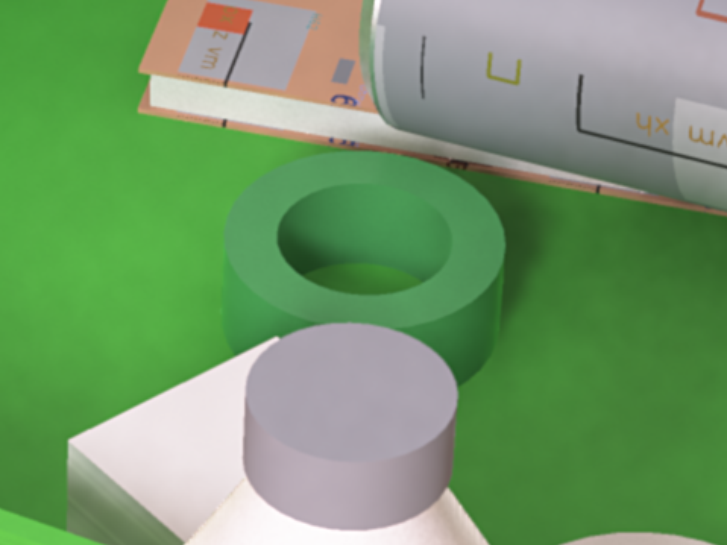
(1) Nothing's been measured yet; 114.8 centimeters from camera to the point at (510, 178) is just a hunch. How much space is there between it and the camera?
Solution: 116.5 centimeters.
